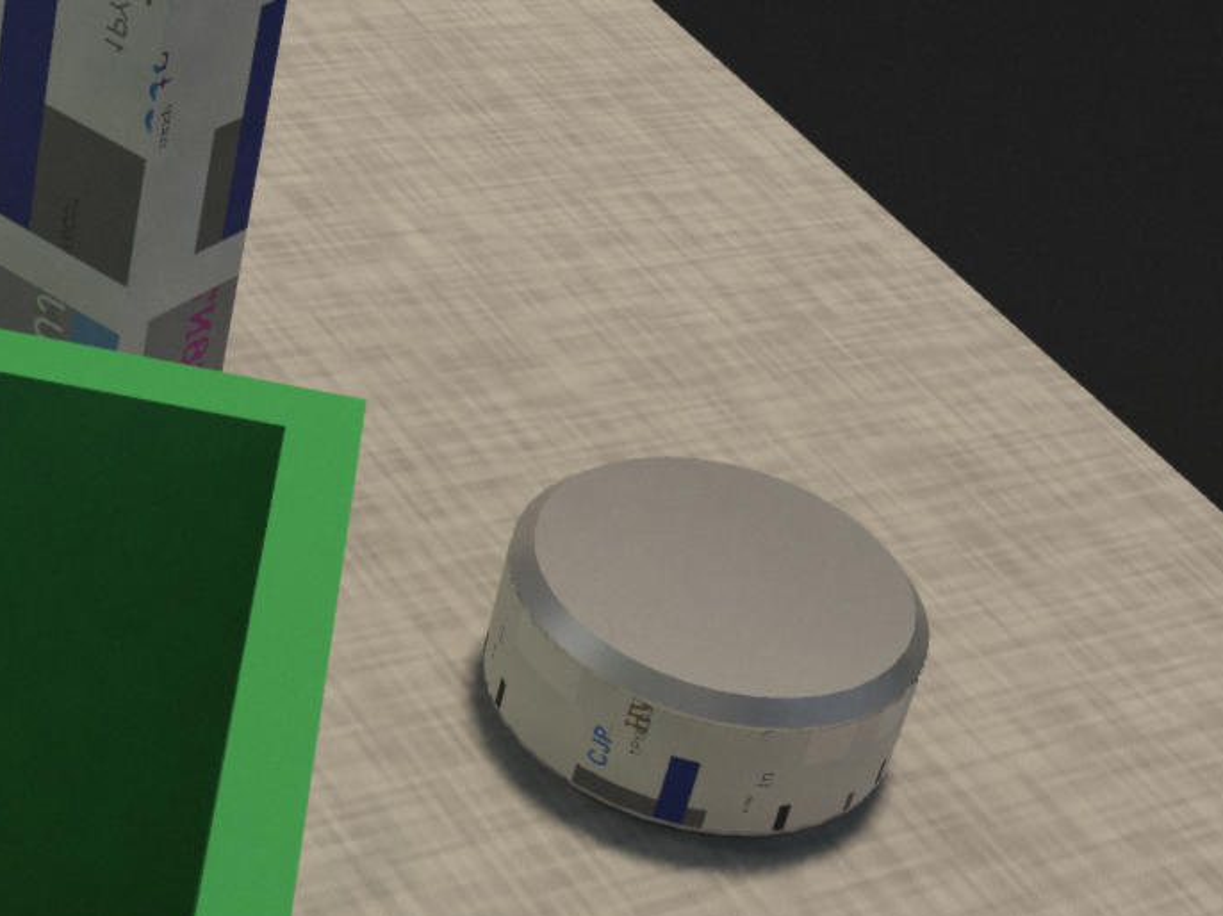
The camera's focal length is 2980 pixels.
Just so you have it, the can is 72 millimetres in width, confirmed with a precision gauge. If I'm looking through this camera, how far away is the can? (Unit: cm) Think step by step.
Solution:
True span = 7.2 cm (given)
Edge pixels: (498, 588), (908, 705)
Span in the image = √((908 - 498)² + (705 - 588)²) = 426 px
Distance from the camera = focal length × true span / span in the image = 2980 × 7.2 / 426 = 50.4 cm
